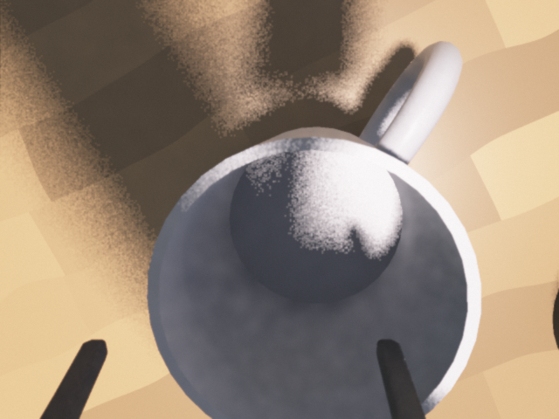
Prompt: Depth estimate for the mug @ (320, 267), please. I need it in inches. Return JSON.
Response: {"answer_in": 8.7}

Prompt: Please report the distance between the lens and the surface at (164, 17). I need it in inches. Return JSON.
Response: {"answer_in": 8.3}

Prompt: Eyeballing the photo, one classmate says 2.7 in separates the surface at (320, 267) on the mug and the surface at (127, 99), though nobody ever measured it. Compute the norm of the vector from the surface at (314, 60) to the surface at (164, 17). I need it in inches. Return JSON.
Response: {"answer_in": 2.6}

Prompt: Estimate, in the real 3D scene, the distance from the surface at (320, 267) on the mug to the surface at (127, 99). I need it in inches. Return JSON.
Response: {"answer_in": 4.4}

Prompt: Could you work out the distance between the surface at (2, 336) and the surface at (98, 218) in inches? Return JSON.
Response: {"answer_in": 3.1}

